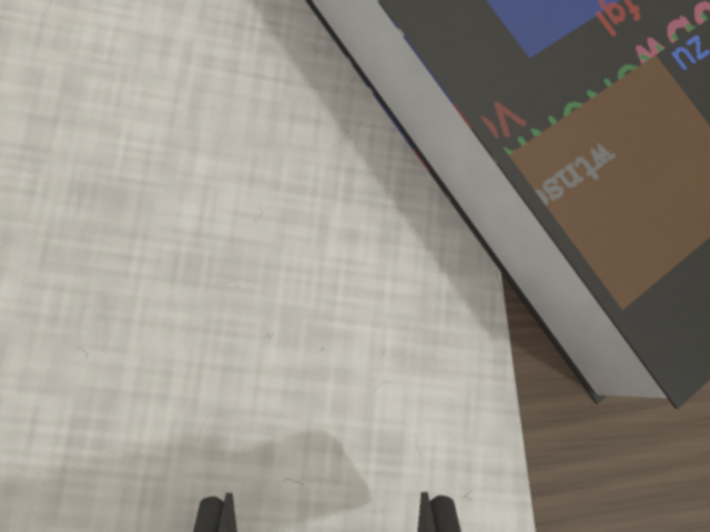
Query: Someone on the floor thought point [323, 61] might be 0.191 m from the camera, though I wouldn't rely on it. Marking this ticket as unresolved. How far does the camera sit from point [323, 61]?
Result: ~0.17 m.
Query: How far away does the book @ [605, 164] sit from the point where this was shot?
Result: ~0.147 m.
